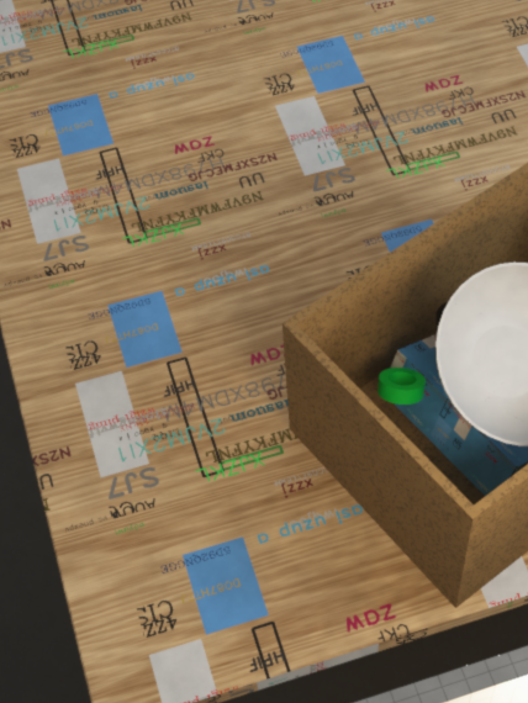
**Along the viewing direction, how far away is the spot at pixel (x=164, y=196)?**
about 5.7 ft

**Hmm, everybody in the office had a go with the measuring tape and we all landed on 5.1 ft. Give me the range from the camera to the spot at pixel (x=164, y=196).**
5.1 ft

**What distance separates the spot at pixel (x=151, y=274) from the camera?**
about 4.9 ft

